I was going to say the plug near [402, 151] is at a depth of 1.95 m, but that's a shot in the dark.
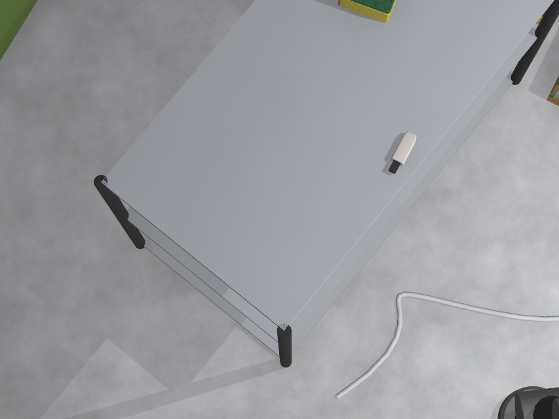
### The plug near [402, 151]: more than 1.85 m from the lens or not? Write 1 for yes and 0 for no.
0

